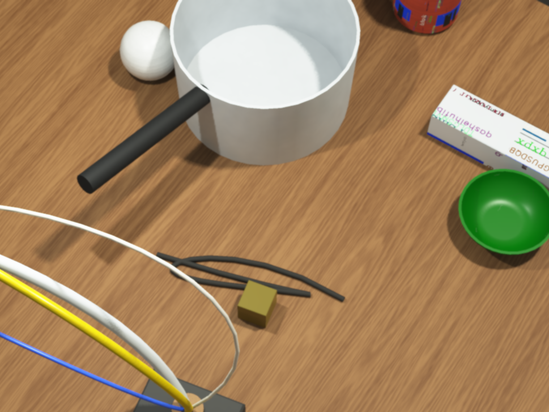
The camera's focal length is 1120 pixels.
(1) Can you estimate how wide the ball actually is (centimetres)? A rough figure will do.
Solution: Roughly 6 cm
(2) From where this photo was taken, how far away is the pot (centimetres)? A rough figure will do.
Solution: Roughly 129 cm
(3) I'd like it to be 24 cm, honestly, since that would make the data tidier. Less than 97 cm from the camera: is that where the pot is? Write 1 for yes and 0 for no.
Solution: 0
